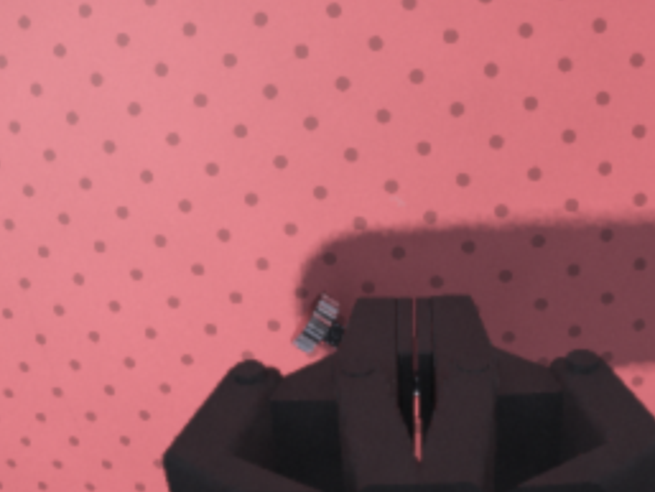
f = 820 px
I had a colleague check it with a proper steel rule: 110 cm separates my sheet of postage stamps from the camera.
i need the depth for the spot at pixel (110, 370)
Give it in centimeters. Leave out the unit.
17.4
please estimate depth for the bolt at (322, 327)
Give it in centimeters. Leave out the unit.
15.1
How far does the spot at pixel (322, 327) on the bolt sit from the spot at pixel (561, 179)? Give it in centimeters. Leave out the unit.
5.2
